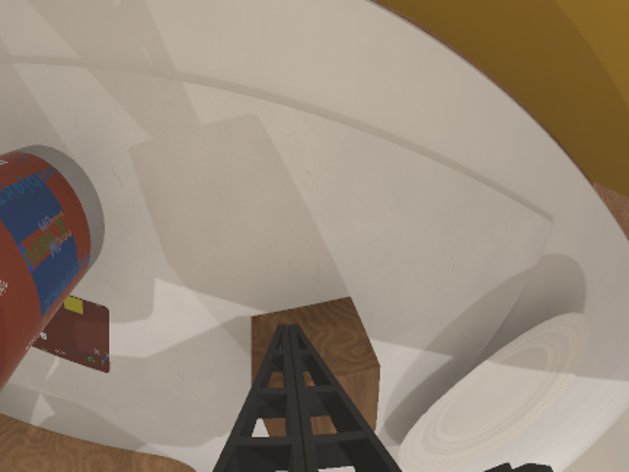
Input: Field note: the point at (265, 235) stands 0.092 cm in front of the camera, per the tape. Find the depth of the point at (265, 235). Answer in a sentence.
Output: About 13.3 cm, going by the photo. Is 0.092 cm a typo?
